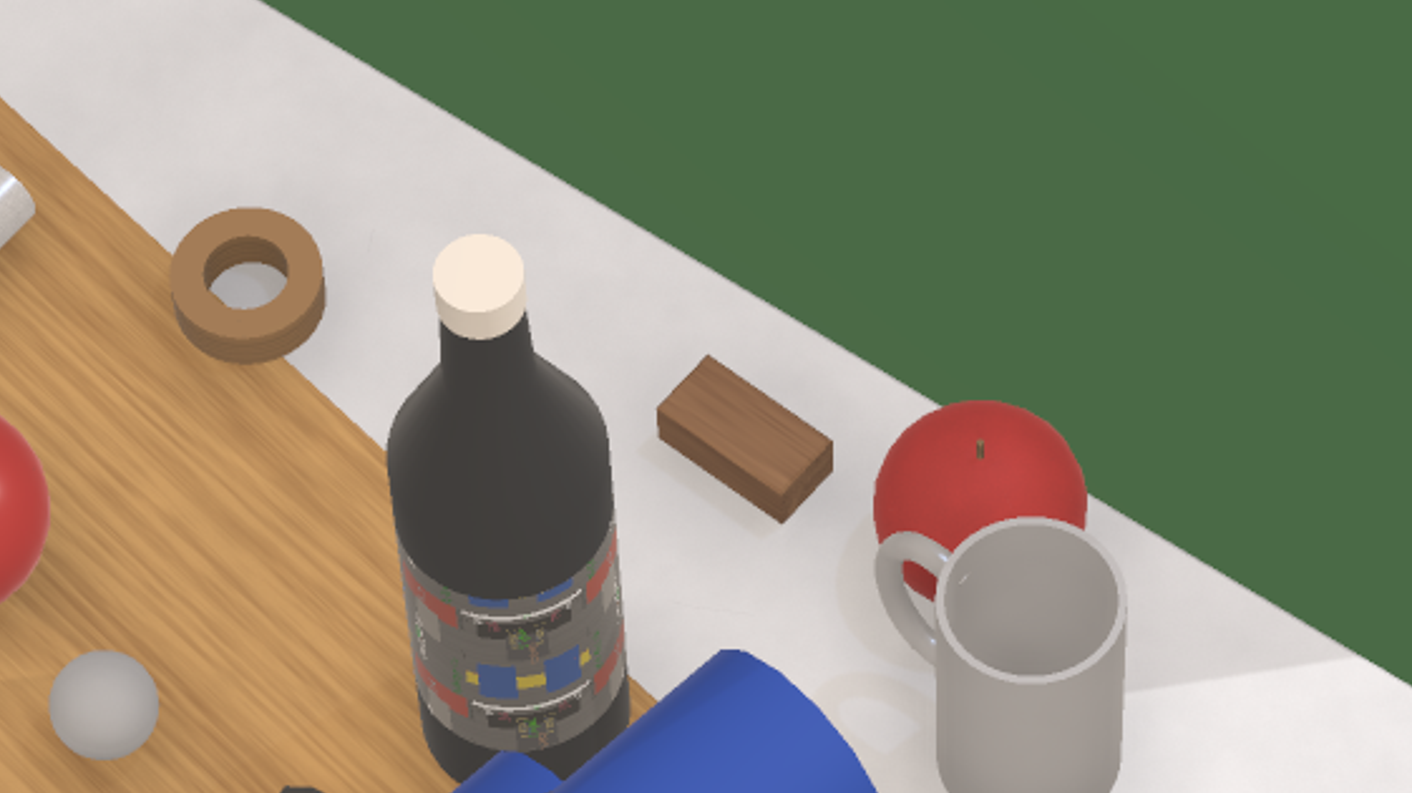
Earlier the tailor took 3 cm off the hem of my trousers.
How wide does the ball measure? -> 4 cm
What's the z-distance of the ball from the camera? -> 268 cm
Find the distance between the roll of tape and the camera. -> 279 cm
